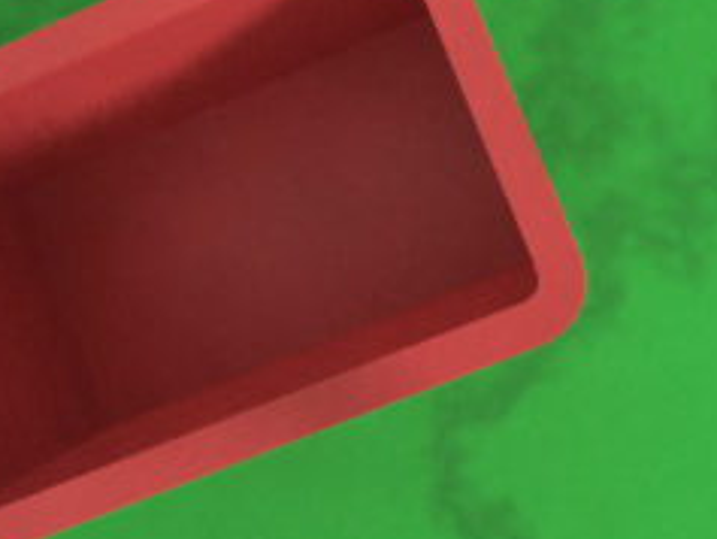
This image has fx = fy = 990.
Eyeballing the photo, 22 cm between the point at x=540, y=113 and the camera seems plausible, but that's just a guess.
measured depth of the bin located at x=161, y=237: 22.1 cm
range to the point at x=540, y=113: 20.7 cm
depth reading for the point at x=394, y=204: 21.1 cm
